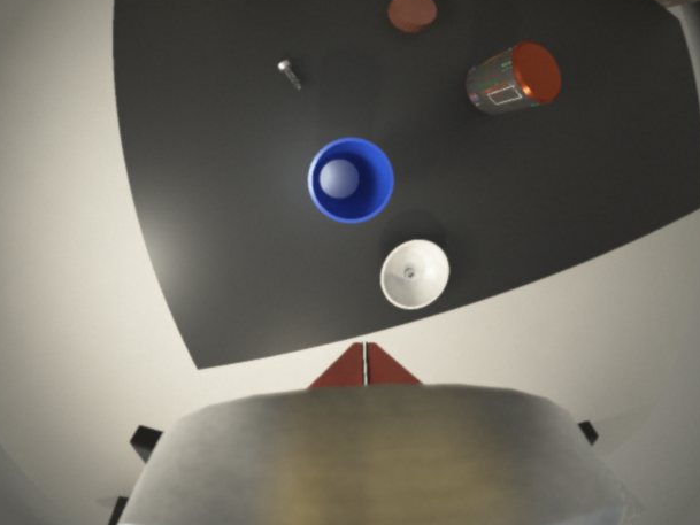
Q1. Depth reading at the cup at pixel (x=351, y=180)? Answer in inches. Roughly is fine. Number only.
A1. 14

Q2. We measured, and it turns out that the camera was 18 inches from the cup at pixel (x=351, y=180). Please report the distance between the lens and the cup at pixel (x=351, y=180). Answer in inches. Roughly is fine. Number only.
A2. 18

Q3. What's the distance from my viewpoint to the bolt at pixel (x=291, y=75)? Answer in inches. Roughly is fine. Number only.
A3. 15

